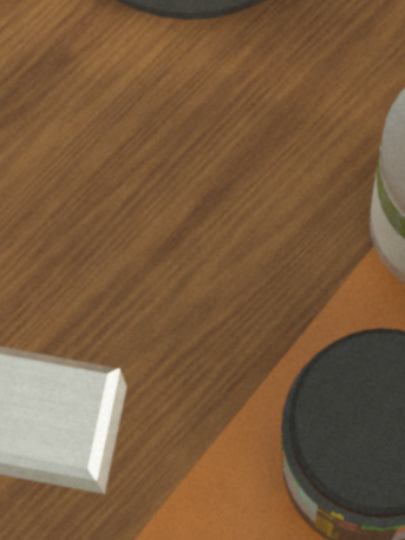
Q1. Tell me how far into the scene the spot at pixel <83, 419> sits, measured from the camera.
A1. About 44.8 centimetres.

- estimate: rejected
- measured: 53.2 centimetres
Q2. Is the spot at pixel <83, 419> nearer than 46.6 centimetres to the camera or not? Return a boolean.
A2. False

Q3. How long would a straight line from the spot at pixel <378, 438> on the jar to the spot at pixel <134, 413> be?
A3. It comes to 17.7 centimetres.

